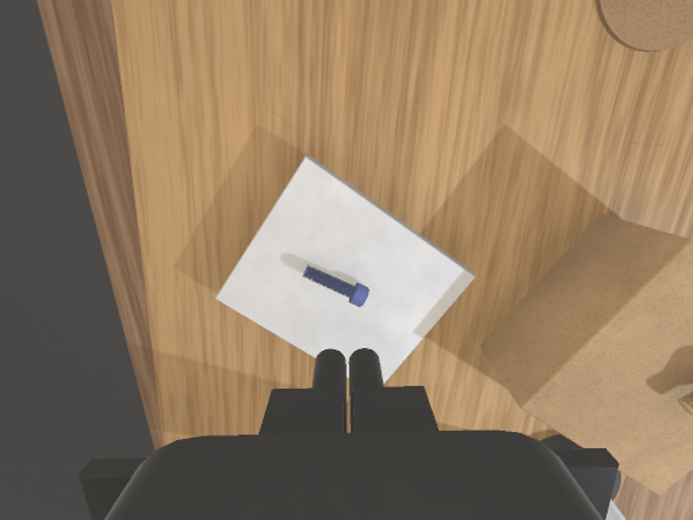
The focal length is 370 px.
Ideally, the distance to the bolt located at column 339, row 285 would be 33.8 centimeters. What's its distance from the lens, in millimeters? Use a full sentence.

In camera coordinates, the bolt located at column 339, row 285 has a depth of 255 mm.

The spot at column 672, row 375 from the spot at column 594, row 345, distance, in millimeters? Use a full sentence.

From the spot at column 672, row 375 to the spot at column 594, row 345 it is 57 mm.

